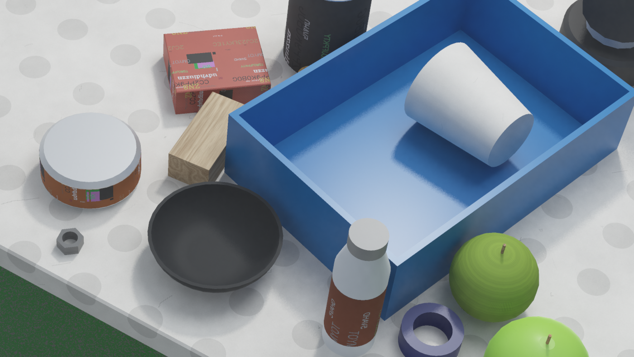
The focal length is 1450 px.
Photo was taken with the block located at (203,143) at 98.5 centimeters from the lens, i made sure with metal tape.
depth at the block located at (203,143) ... 98.5 centimeters
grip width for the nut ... 1.7 centimeters
